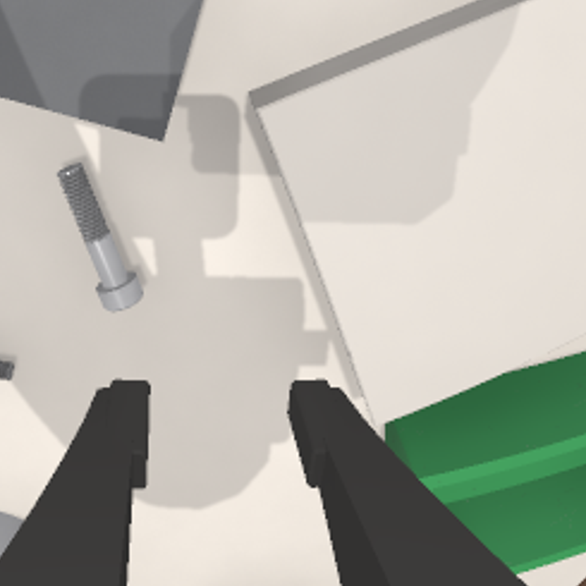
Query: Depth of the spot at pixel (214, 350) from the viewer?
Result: about 25.7 centimetres
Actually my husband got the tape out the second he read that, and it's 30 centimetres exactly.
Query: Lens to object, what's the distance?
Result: 30 centimetres
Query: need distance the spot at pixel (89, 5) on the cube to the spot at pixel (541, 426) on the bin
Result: about 25.1 centimetres
